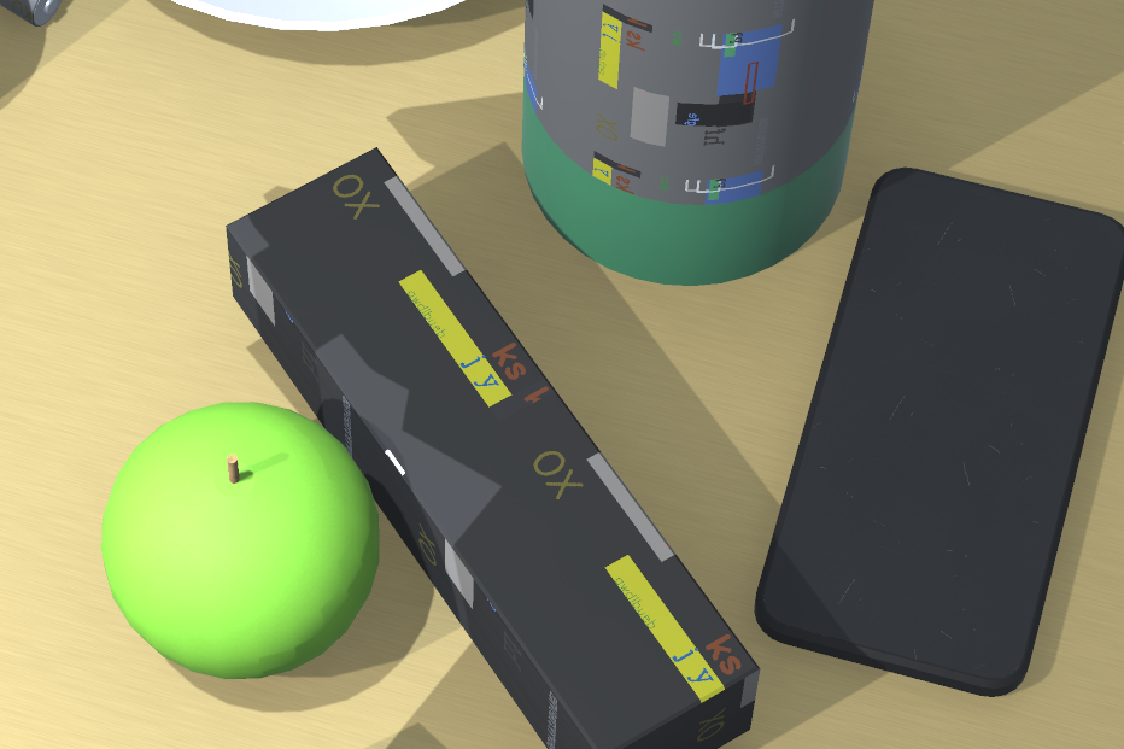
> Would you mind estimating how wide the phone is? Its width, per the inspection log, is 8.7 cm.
8.7 cm
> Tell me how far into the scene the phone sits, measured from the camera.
approximately 119.4 cm
